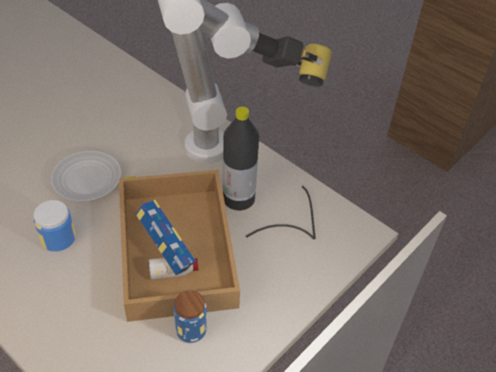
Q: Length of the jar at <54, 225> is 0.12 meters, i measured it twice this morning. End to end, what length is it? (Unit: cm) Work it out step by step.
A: Real size = 12.0 cm (given)
Answer: 12.0 cm
